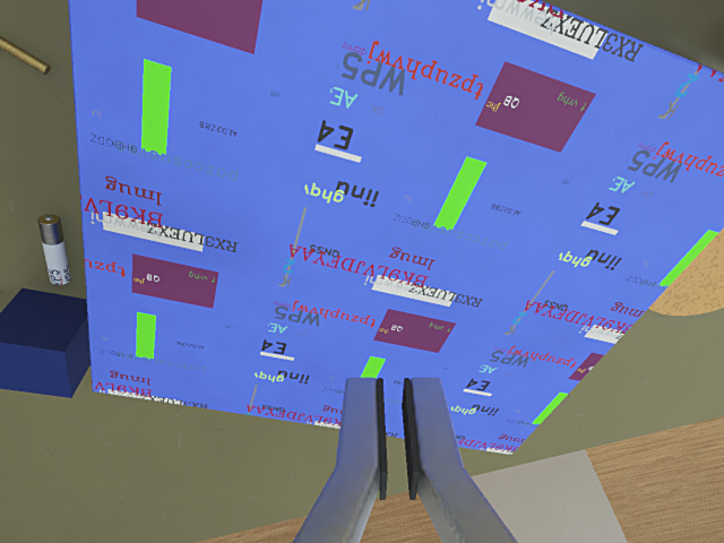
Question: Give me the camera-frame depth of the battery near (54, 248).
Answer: approximately 257 mm

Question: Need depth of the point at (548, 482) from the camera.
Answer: approximately 1461 mm

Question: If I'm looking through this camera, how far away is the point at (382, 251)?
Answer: approximately 191 mm

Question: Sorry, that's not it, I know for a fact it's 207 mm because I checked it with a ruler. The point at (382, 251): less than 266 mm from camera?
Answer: yes

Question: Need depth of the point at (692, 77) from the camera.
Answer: approximately 164 mm

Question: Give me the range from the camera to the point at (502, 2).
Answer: approximately 148 mm

